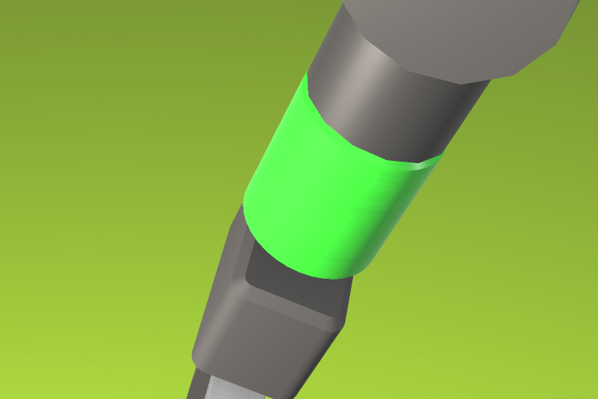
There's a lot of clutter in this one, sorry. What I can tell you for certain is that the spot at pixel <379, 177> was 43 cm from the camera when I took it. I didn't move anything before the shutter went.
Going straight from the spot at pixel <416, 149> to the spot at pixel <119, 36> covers 292.7 cm.
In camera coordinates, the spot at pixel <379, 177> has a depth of 43 cm.
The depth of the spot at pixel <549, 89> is 310.9 cm.
